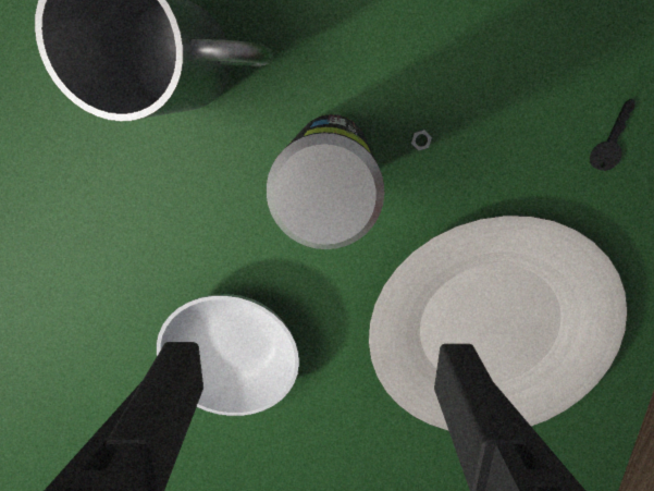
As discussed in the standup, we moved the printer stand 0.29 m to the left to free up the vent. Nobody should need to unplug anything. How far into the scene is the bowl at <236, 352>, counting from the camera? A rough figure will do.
0.37 m

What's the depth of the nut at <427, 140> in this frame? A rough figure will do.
0.3 m

